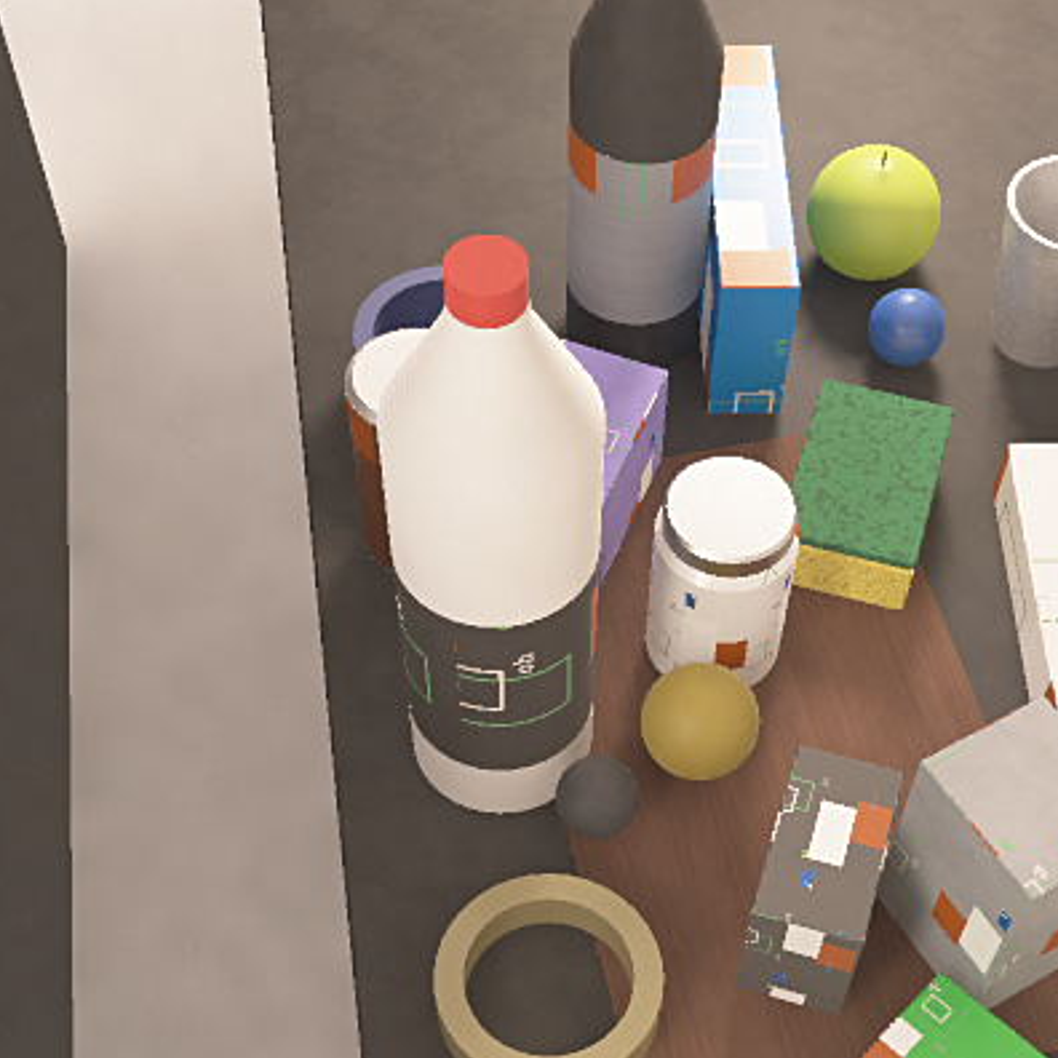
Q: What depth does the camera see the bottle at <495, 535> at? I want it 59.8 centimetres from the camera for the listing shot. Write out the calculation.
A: Actual span ≈ 8.3 cm
Endpoints: (388, 523), (599, 523)
Span in the image = 599 - 388 = 211 px
Focal length ≈ 1820 px
Depth = focal length * actual span / span in the image = 1820 * 8.3 / 211 = 71.6 cm
